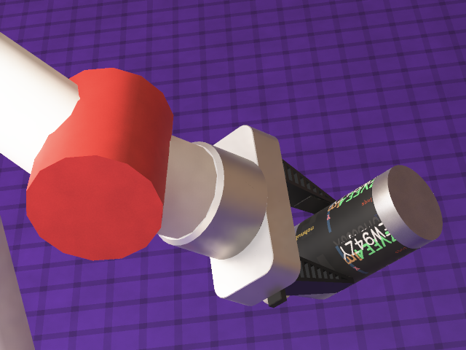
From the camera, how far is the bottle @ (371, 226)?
901 millimetres.
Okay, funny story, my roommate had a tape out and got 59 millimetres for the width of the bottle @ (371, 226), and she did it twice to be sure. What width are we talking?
59 millimetres.
